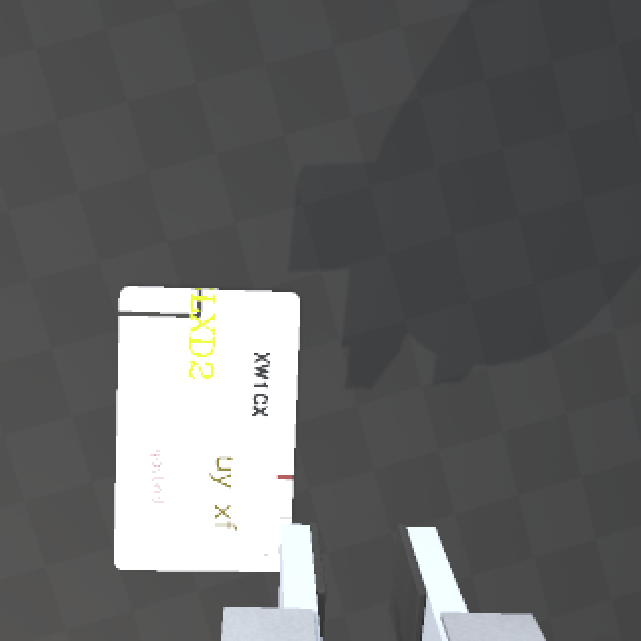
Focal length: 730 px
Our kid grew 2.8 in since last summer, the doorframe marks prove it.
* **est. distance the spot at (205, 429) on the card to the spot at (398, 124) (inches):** 4.2
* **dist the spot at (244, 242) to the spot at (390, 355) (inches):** 2.2
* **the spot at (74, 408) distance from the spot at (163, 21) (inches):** 4.6
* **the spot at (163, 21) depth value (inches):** 8.4
